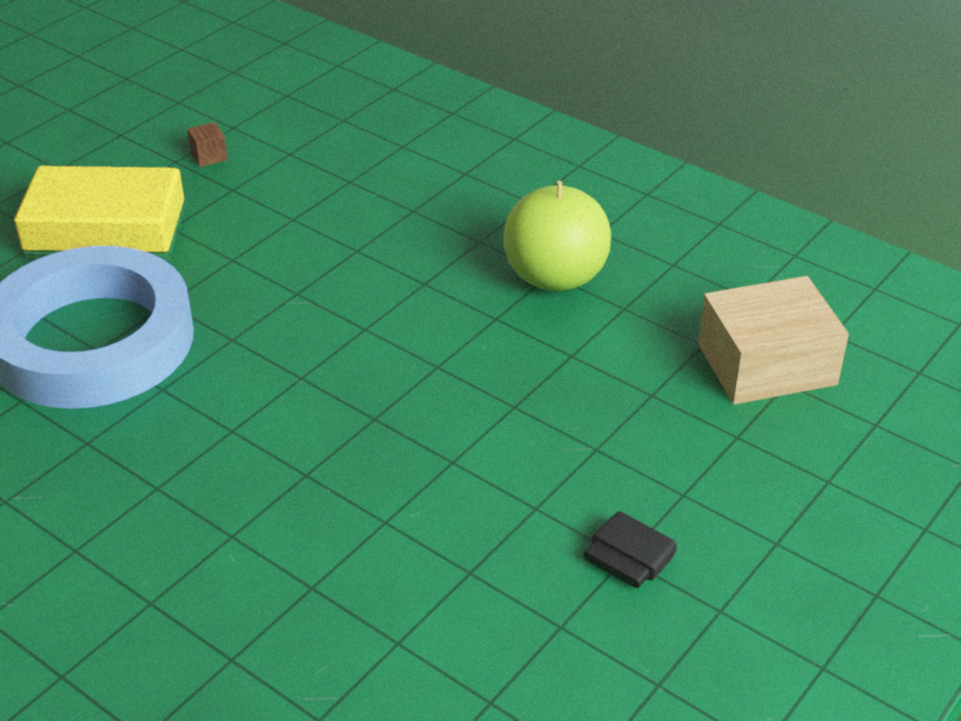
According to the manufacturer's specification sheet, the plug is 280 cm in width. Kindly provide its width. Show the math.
280 cm can't be right, so I'll go by the picture.
Distance from the camera ≈ 68.7 cm
Edge pixels: (596, 531), (663, 568)
Size in pixels = √((663 - 596)² + (568 - 531)²) = 77 px
Focal length ≈ 1480 px
True size = distance from the camera × size in pixels / focal length = 68.7 × 77 / 1480 = 3.6 cm
